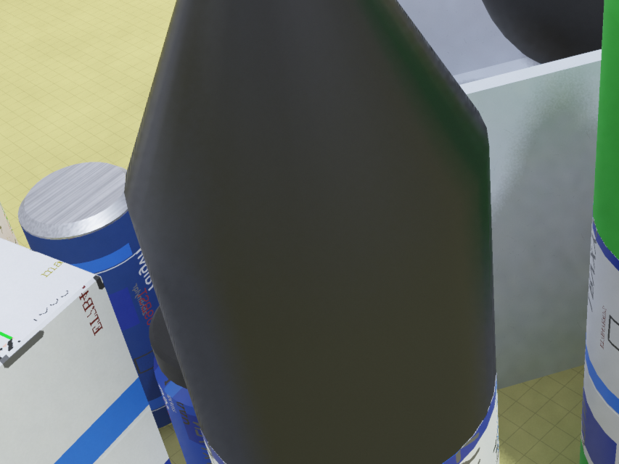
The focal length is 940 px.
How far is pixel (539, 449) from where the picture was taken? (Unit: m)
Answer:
0.43 metres
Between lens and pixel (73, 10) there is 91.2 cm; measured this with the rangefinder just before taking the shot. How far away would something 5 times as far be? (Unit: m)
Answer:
4.56 metres
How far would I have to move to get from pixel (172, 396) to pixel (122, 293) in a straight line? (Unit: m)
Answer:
0.062 metres
